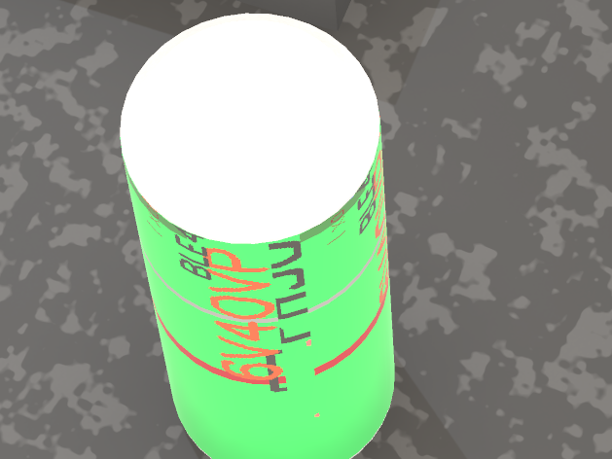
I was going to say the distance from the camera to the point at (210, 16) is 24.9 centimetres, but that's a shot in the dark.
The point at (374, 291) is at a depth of 70.3 centimetres.
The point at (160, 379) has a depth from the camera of 78 centimetres.
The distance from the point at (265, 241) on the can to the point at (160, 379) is 13.6 centimetres.
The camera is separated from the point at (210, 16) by 82.5 centimetres.
